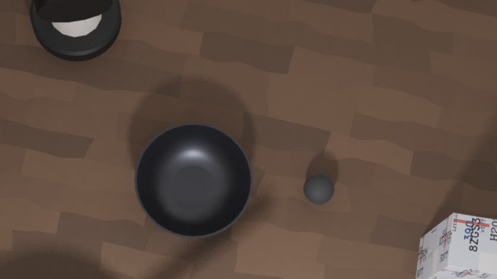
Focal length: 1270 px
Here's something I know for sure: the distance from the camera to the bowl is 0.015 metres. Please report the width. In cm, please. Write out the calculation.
0.015 metres can't be right, so I'll go by the picture.
Distance from the camera ≈ 170.3 cm
Edges: (152, 221), (234, 139)
Apparent size = √((234 - 152)² + (221 - 139)²) = 116 px
Real size = distance from the camera × apparent size / focal length = 170.3 × 116 / 1270 = 15.6 cm
